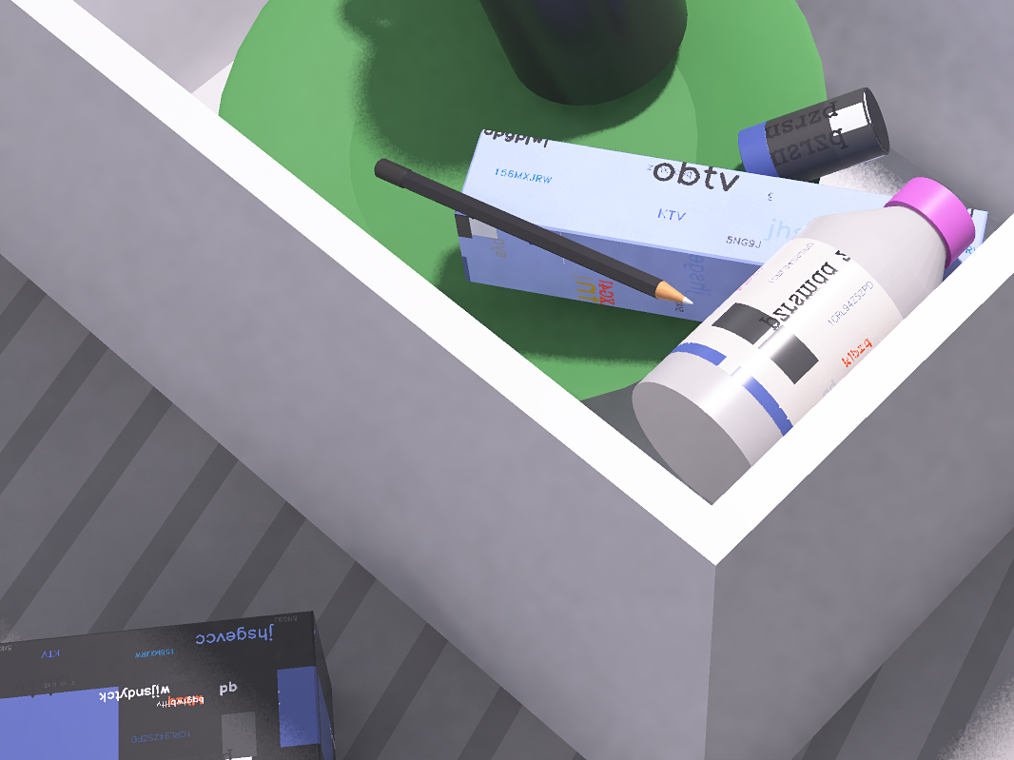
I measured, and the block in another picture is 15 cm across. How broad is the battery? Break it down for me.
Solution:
Distance ≈ 89.7 cm
Edge pixels: (802, 108), (824, 175)
Span in pixels = √((824 − 802)² + (175 − 108)²) = 71 px
Focal length ≈ 2460 px
Physical span = distance × span in pixels ÷ focal length = 89.7 × 71 ÷ 2460 = 2.6 cm
